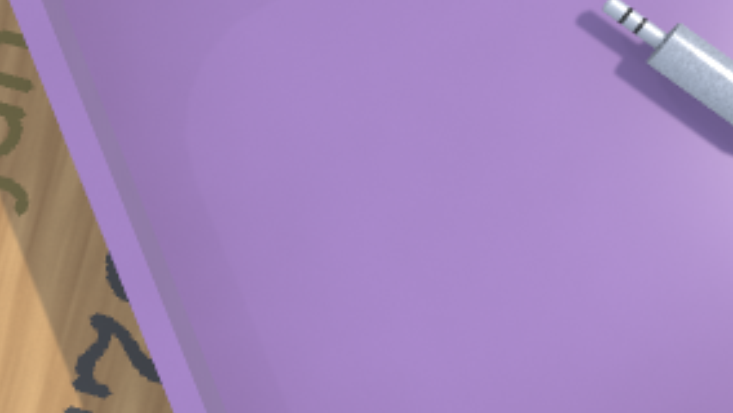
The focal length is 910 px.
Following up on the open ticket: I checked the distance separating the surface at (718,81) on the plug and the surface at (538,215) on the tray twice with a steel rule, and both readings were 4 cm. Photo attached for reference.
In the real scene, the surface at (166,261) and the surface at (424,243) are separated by 5 cm, point to point.
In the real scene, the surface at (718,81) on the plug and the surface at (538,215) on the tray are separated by 4 cm, point to point.
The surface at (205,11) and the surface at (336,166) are 4 cm apart.
